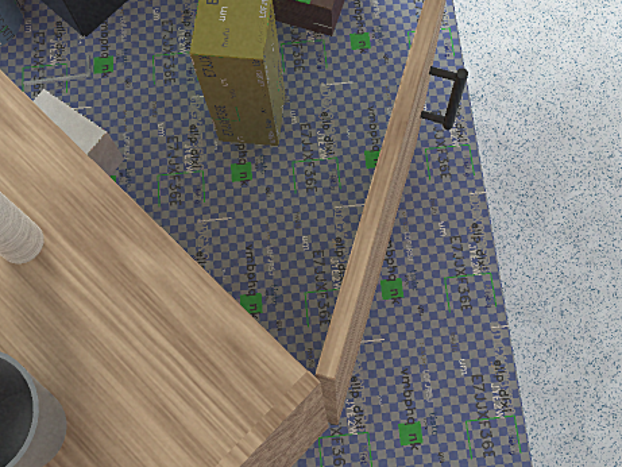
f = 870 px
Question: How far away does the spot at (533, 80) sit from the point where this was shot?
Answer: 180.5 cm

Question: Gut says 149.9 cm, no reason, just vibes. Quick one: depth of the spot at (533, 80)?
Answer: 180.5 cm

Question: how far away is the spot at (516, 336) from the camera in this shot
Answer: 164.9 cm

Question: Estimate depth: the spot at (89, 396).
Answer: 59.1 cm

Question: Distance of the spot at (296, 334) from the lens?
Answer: 96.5 cm

